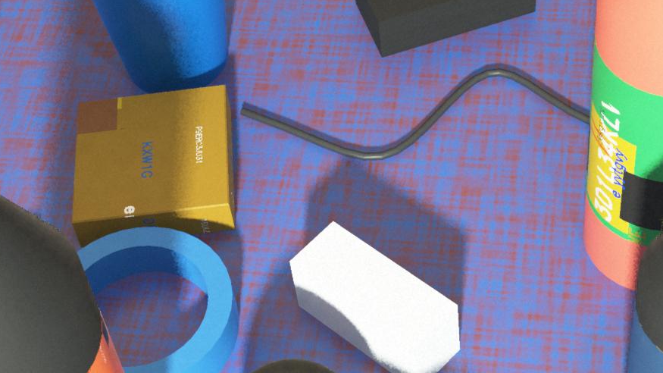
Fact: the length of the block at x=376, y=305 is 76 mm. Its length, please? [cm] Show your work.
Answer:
Real span = 7.6 cm (your figure)
Answer: 7.6 cm
